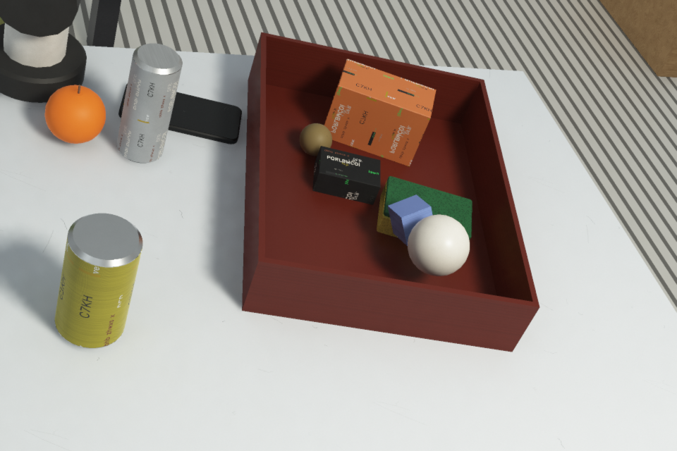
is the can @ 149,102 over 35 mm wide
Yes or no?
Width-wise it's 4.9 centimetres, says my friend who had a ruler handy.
Yes.

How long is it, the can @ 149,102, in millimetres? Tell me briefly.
The span of the can @ 149,102 along its longest direction is 130 mm.

